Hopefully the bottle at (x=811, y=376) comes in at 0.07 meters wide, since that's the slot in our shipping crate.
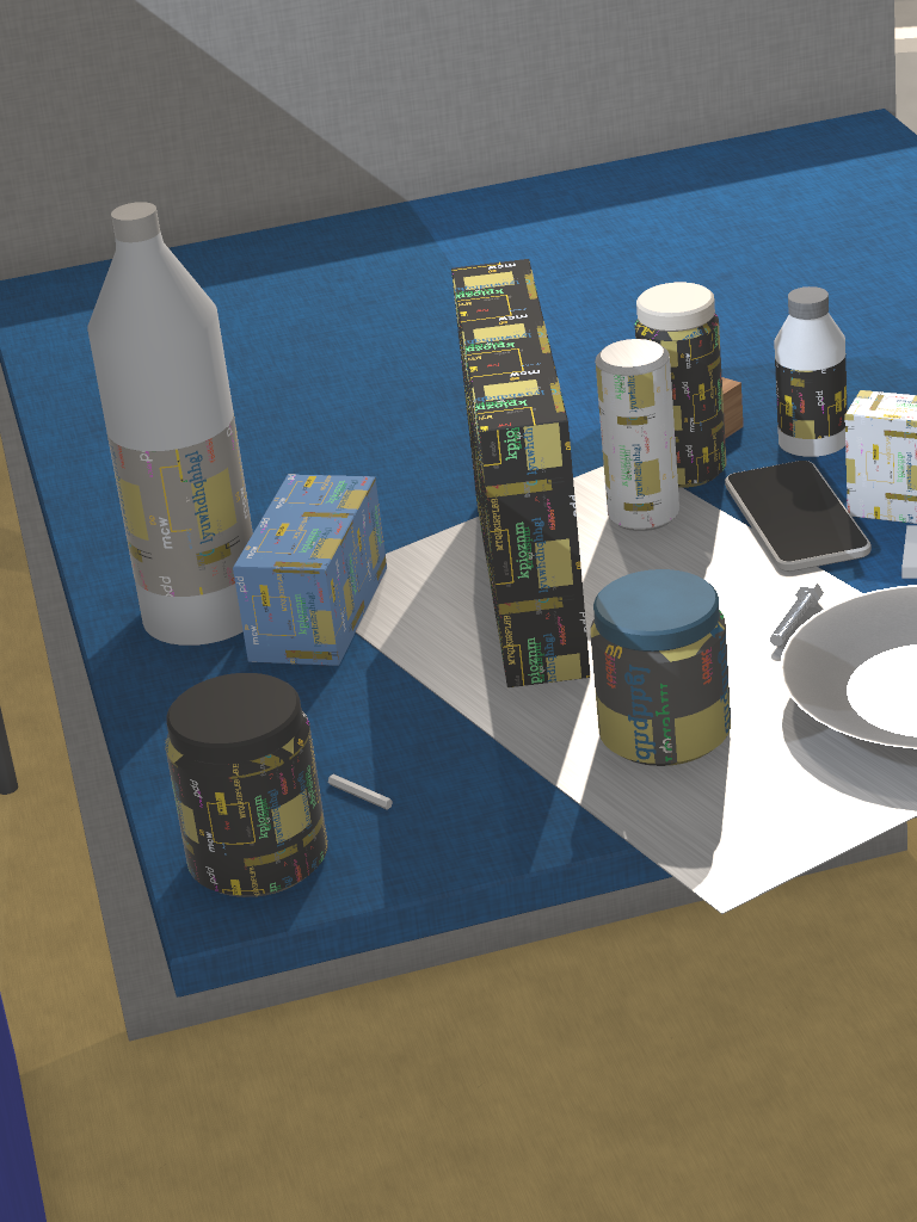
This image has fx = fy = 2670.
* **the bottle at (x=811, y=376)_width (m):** 0.05
